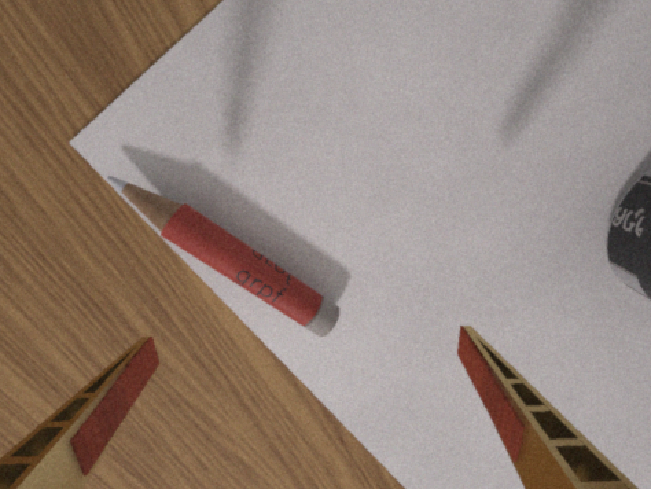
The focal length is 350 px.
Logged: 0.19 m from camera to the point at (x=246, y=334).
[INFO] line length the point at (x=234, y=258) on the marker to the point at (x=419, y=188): 0.088 m.
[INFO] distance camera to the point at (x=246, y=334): 0.19 m.
